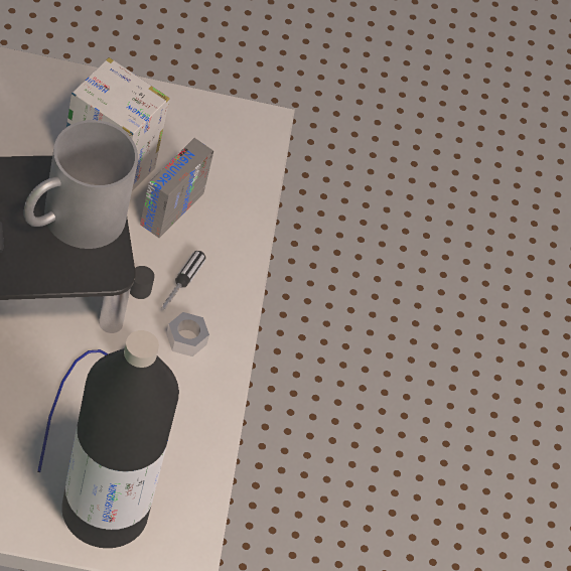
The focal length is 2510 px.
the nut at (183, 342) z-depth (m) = 2.63
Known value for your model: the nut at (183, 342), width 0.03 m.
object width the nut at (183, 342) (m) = 0.03
